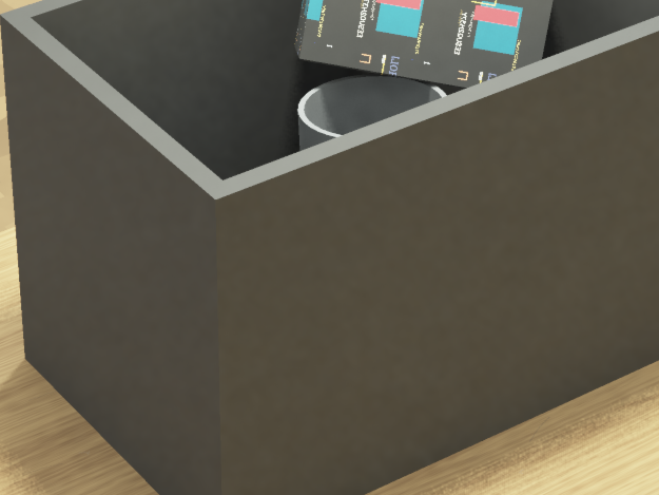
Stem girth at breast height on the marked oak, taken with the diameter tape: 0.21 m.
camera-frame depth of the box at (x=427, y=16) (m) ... 1.4
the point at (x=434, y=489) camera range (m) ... 1.4
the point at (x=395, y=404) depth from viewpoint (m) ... 1.4
